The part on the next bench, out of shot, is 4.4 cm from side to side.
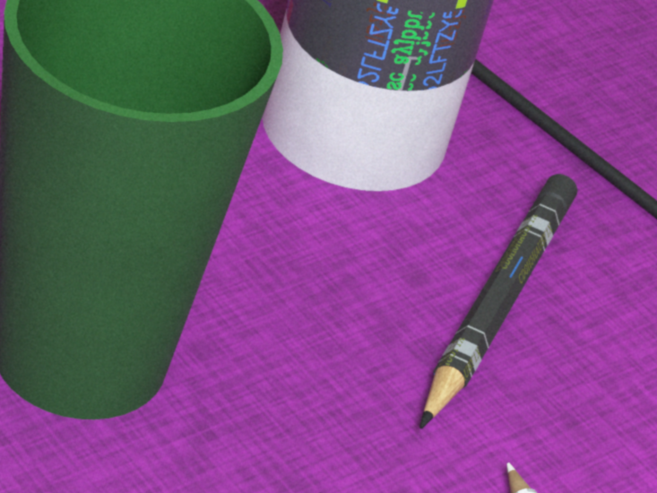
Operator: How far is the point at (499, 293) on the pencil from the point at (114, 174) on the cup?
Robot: The distance is about 16.6 cm.
